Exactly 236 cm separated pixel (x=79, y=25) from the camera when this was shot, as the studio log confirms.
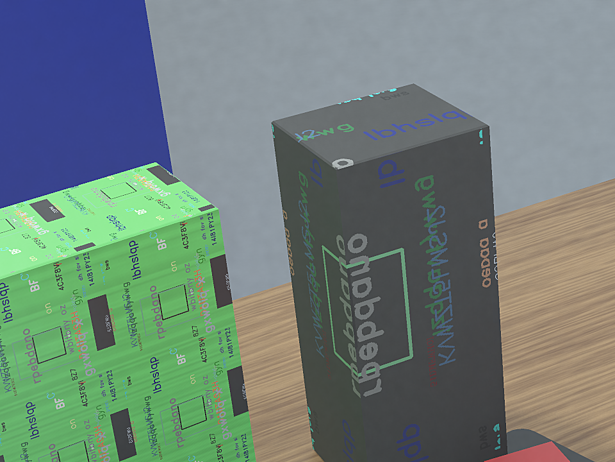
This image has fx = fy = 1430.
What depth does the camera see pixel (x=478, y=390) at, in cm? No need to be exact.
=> 79 cm
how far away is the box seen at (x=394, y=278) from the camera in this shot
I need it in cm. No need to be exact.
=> 73 cm
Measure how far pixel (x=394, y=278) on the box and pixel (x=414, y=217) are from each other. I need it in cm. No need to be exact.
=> 3 cm
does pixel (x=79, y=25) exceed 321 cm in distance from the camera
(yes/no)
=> no
